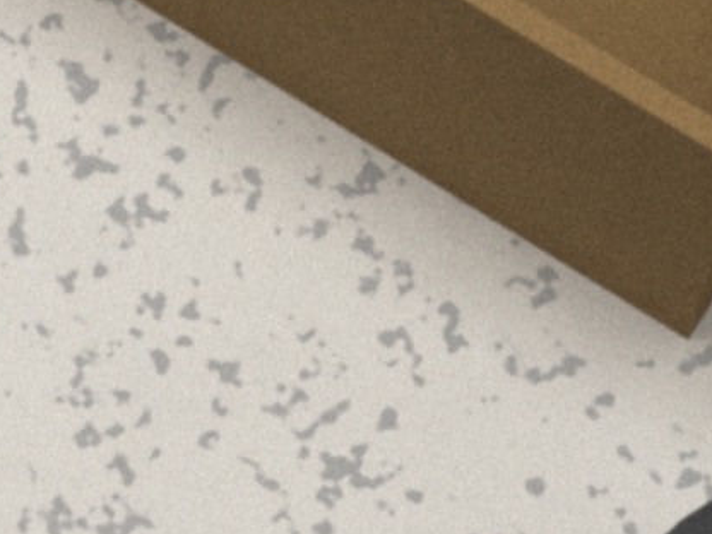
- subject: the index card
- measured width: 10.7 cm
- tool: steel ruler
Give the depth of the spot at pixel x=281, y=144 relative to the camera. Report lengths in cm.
Around 129.3 cm
